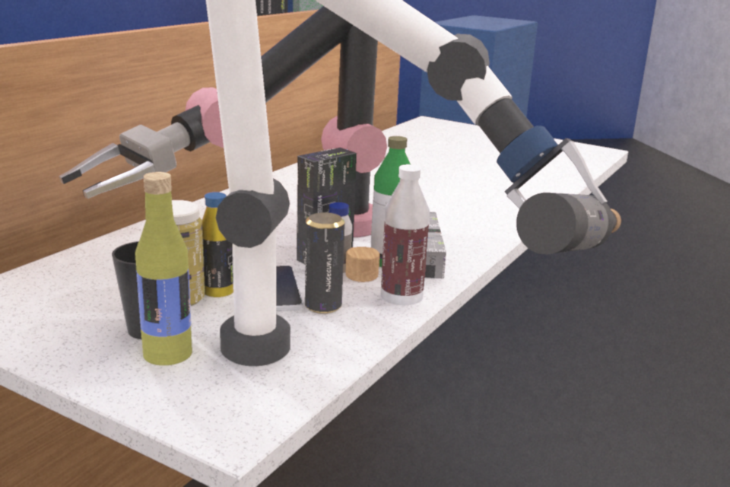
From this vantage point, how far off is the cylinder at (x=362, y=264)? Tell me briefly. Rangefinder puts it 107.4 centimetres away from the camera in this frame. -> The cylinder at (x=362, y=264) is at a depth of 107.4 centimetres.
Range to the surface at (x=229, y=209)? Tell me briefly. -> In camera coordinates, the surface at (x=229, y=209) has a depth of 80.7 centimetres.
